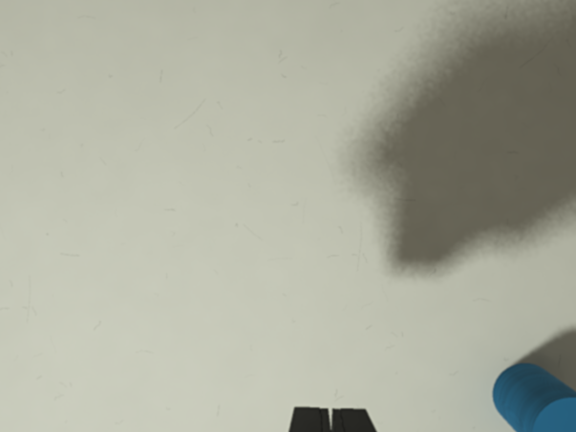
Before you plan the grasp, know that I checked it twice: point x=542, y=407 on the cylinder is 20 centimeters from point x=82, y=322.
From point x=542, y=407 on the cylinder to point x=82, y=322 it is 20 centimeters.
